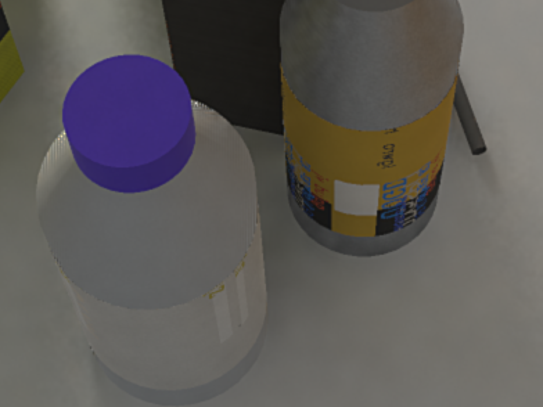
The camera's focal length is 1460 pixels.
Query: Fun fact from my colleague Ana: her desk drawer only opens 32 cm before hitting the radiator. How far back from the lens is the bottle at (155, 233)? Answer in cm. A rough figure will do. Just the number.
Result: 35
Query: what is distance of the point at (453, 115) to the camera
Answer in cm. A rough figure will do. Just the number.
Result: 48
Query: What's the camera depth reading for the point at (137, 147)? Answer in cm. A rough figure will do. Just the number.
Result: 33
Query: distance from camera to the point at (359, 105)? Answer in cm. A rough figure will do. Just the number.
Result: 38
